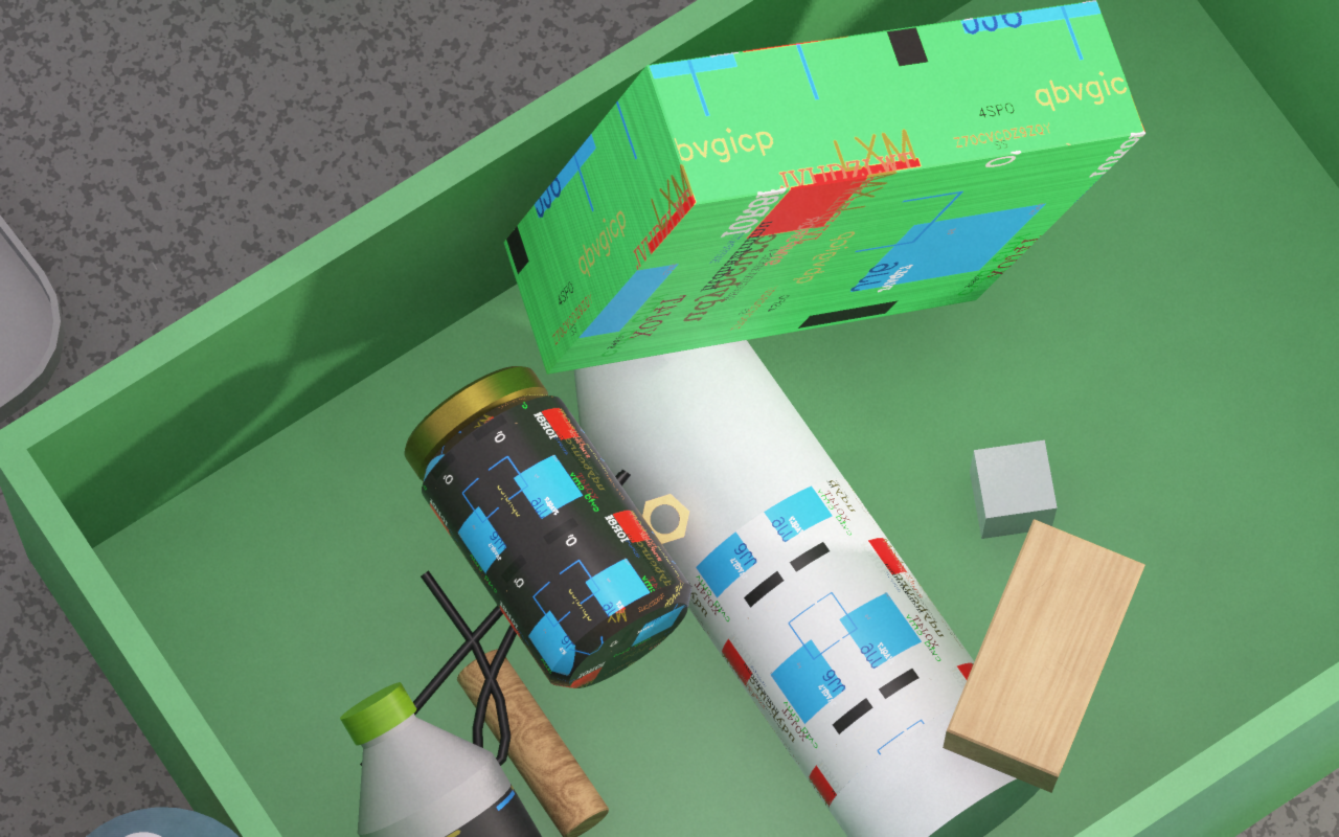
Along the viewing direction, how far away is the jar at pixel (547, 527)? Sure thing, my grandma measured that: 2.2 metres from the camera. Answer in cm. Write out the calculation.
Depth ≈ 220.0 cm (your figure)
No estimate is needed, so the answer is 220.0 cm.
